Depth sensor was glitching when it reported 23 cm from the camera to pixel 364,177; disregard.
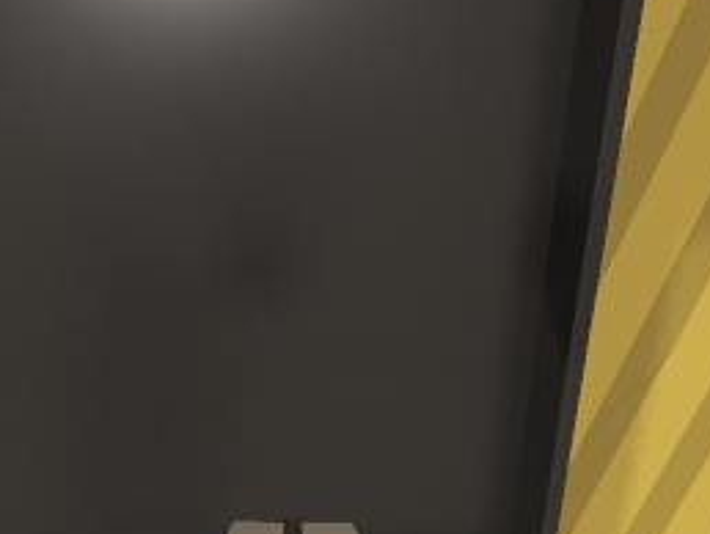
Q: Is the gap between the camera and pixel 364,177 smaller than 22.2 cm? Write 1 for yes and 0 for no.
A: 1
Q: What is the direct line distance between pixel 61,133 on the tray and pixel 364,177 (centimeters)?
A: My estimate is 5.5 cm.
